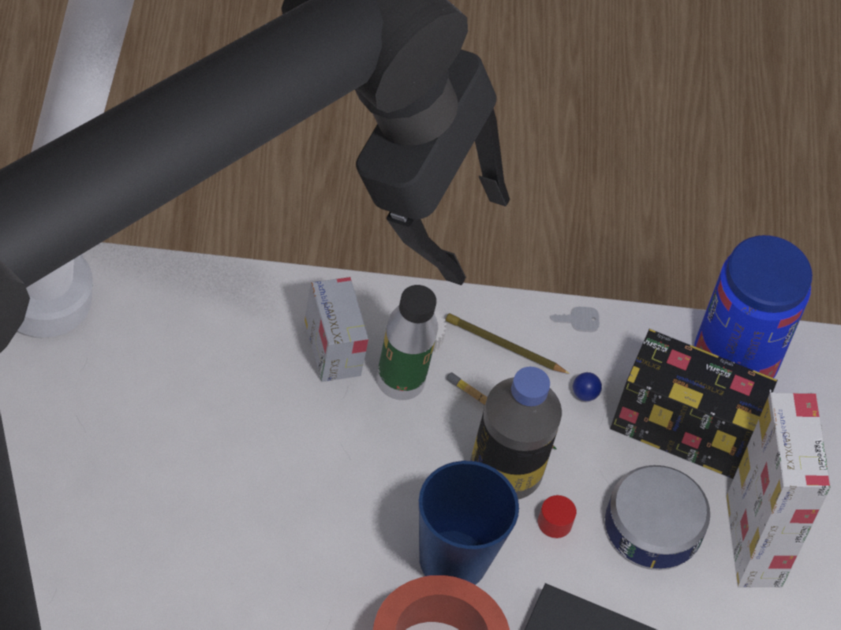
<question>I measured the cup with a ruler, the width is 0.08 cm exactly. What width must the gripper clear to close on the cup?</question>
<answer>About 0.08 metres, going by the photo. Is 0.08 cm a typo?</answer>
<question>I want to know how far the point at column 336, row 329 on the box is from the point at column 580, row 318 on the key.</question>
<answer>0.24 metres</answer>
